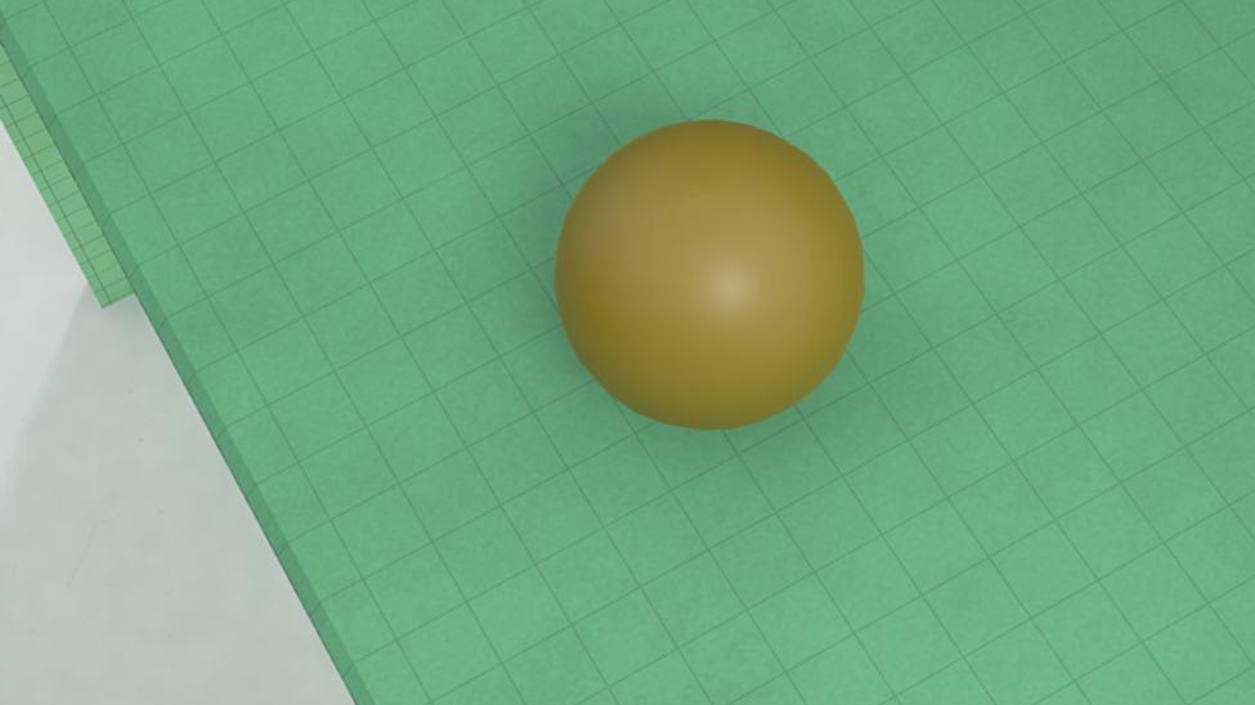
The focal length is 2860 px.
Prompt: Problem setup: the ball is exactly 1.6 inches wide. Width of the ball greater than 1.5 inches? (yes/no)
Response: Yes

